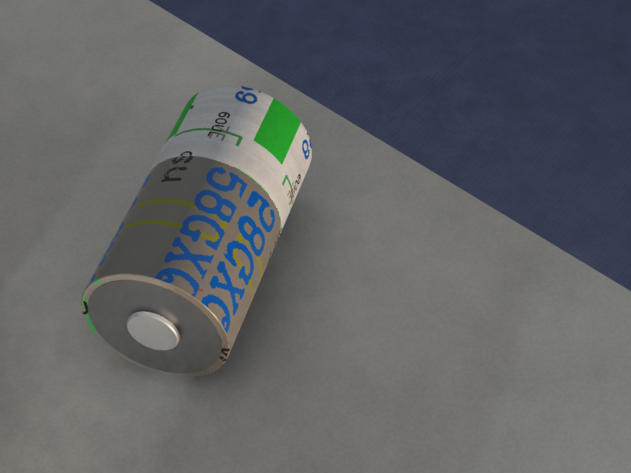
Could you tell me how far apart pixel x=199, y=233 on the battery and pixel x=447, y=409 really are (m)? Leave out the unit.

0.064

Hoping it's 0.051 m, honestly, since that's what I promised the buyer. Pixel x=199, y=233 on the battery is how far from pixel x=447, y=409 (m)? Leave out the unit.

0.064

